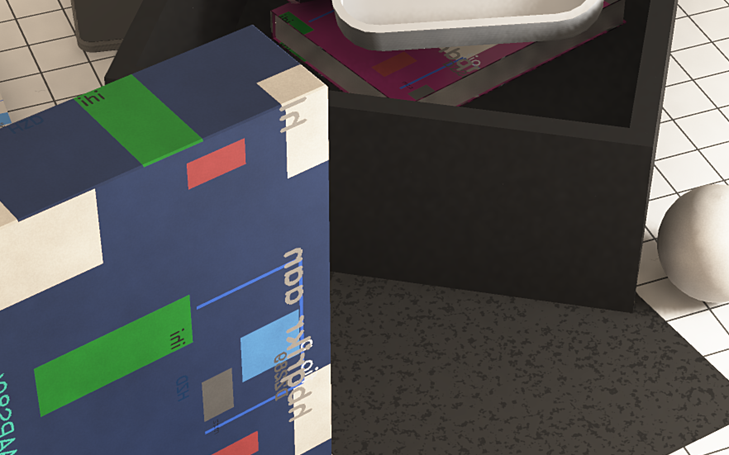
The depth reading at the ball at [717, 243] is 110 cm.
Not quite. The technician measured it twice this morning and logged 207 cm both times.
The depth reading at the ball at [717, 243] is 207 cm.
